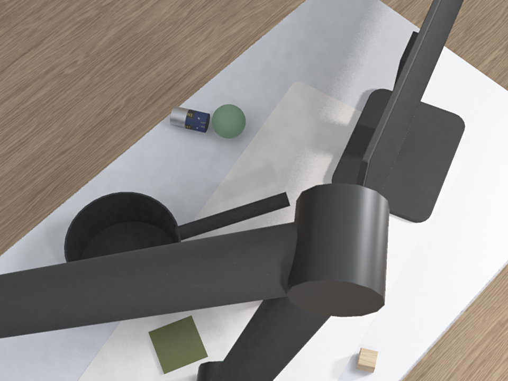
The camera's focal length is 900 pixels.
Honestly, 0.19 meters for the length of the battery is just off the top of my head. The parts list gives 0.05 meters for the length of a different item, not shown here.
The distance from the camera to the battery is 1.5 meters.
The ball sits 1.47 meters from the camera.
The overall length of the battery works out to 0.07 meters.
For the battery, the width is 0.03 meters.
